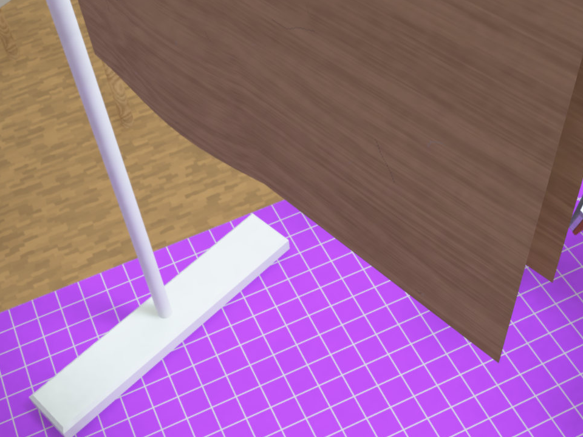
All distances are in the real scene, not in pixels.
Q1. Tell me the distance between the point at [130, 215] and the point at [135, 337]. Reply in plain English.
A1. Looks like 9 cm.

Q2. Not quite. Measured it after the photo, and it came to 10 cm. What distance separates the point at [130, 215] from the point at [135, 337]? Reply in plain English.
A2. From what you told me, 10 cm.

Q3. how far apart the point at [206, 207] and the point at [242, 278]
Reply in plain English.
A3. Straight line: 135 cm.

